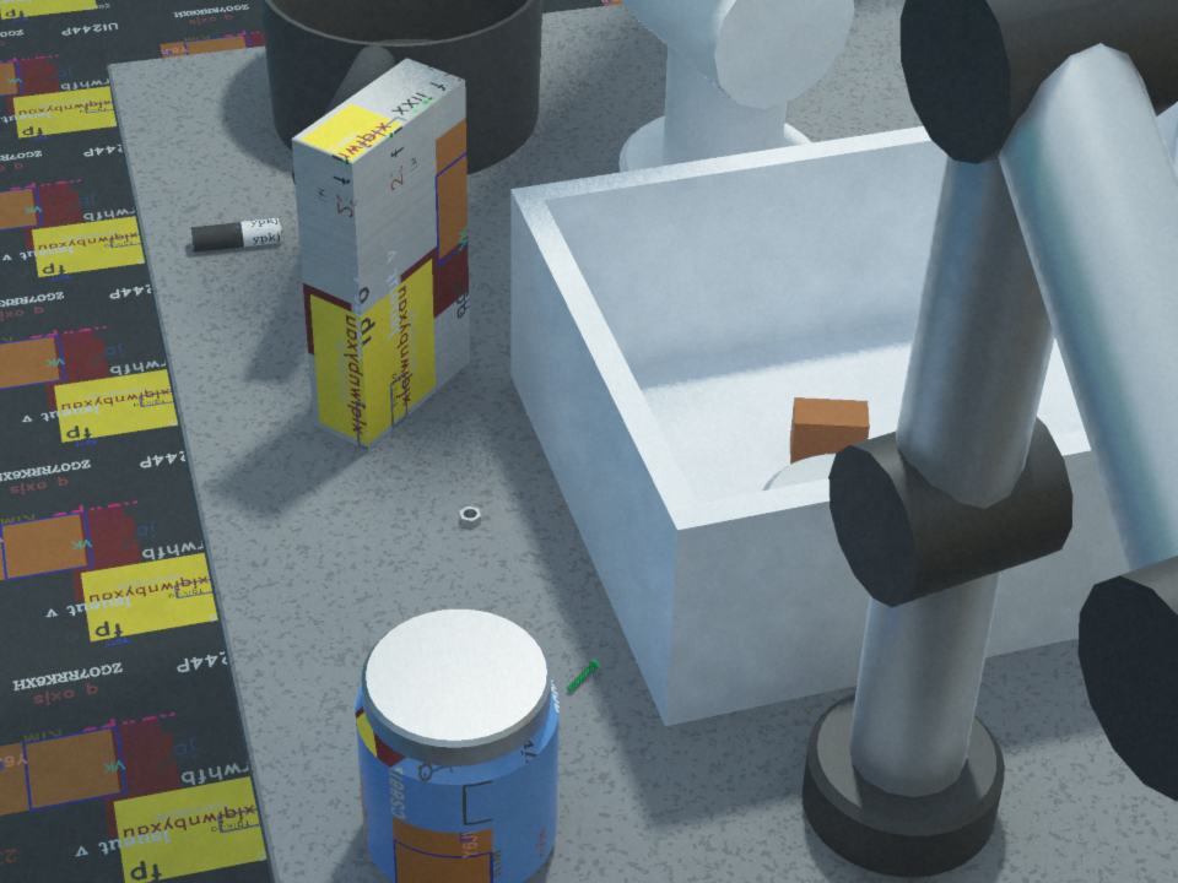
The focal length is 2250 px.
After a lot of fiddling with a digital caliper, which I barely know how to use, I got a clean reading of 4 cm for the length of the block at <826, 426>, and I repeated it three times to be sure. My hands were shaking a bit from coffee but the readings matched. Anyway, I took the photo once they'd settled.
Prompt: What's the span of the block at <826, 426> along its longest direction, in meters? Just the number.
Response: 0.04

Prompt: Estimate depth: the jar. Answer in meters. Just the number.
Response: 0.902

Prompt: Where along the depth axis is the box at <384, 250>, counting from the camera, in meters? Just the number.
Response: 1.128

